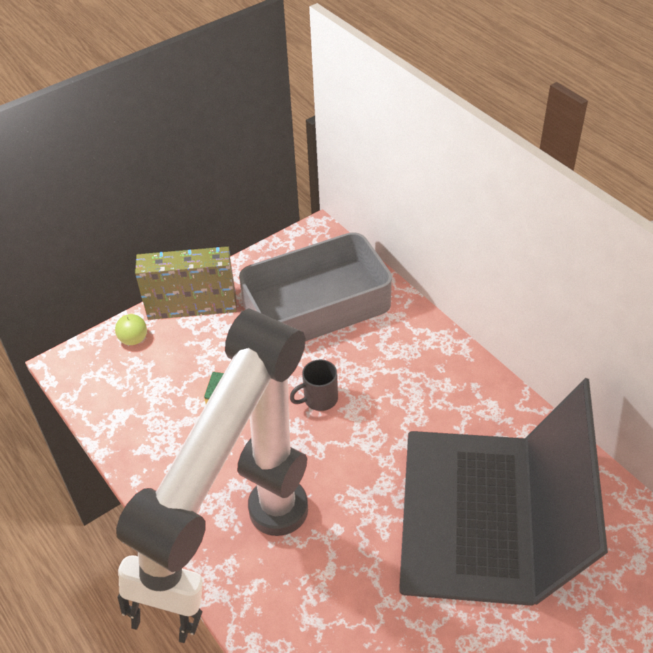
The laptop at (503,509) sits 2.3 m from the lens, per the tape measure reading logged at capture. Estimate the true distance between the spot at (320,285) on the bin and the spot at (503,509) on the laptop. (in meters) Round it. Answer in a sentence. The segment joining the spot at (320,285) on the bin and the spot at (503,509) on the laptop has a length of 0.9 m.
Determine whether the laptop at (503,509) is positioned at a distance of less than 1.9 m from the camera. No
